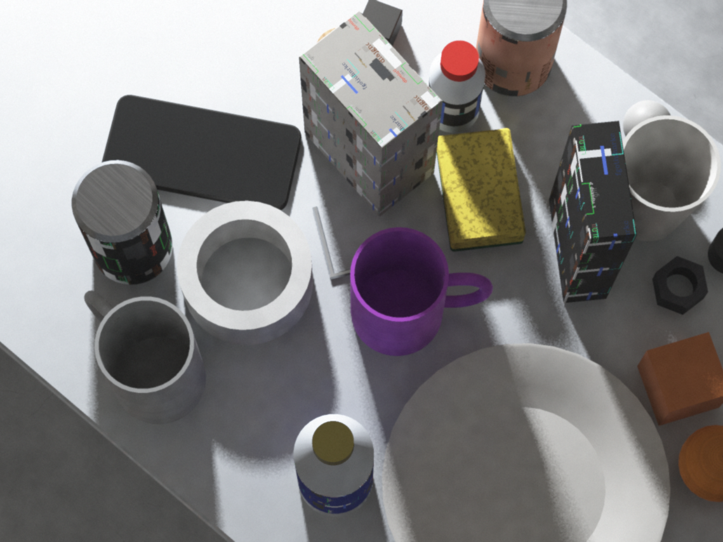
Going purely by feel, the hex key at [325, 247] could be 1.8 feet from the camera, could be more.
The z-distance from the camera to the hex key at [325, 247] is 4.9 feet.
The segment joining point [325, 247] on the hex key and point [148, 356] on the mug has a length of 0.6 feet.
